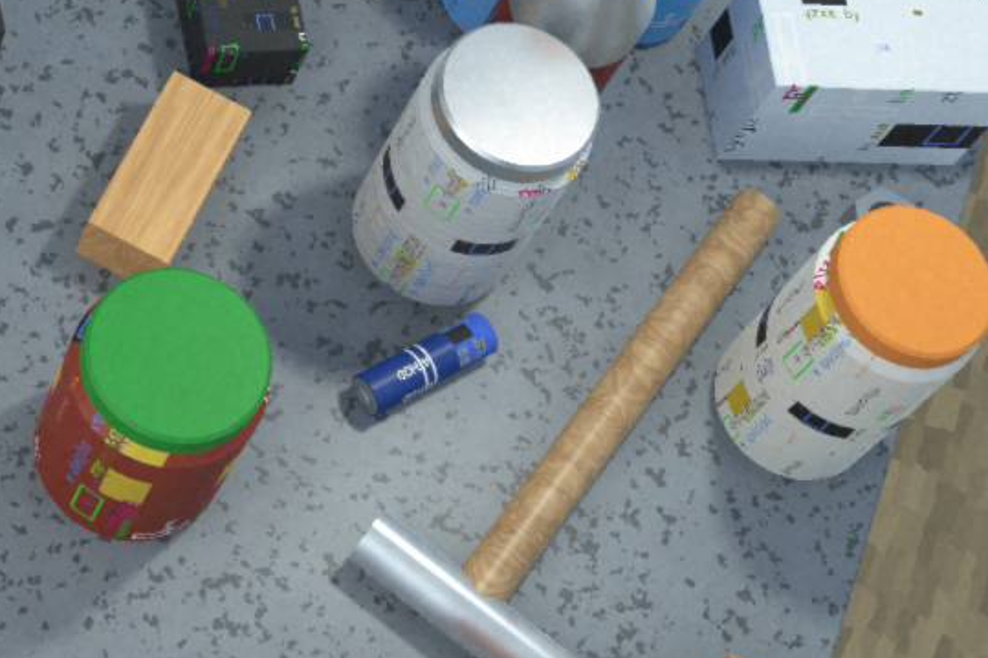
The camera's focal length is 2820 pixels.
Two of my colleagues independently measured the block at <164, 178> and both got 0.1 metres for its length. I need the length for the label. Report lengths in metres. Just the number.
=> 0.1
